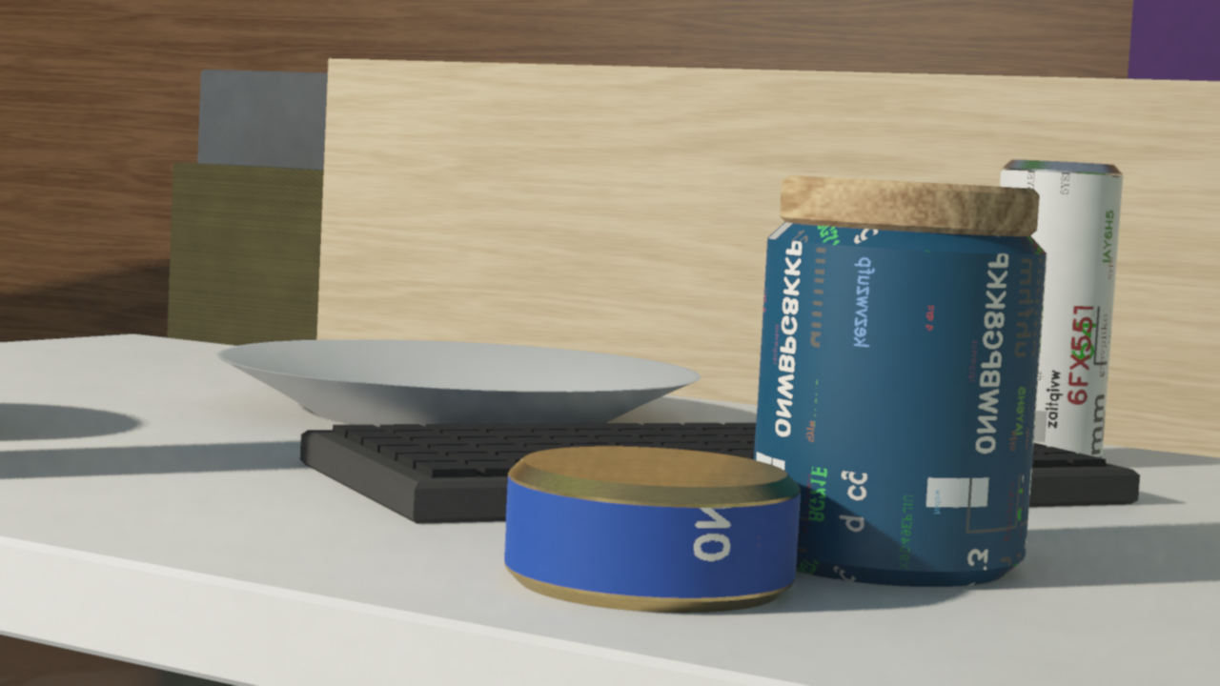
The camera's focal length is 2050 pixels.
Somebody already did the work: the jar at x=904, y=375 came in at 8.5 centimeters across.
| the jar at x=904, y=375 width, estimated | 8.5 centimeters |
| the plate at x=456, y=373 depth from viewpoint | 105.6 centimeters |
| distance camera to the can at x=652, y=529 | 55.6 centimeters |
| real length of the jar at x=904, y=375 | 12 centimeters |
